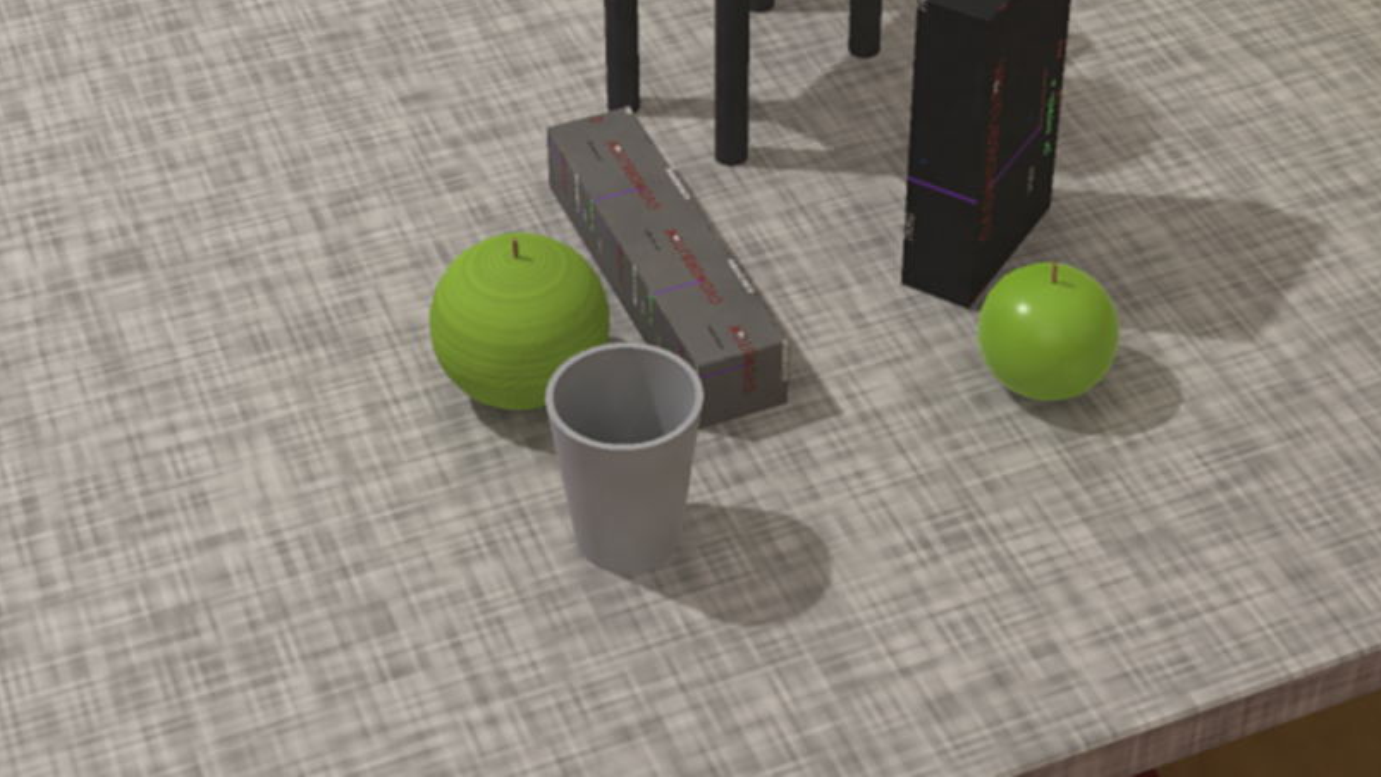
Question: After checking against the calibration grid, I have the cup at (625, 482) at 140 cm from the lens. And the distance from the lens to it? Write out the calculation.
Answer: Depth = 140.0 cm (given)
Answer: 140.0 cm
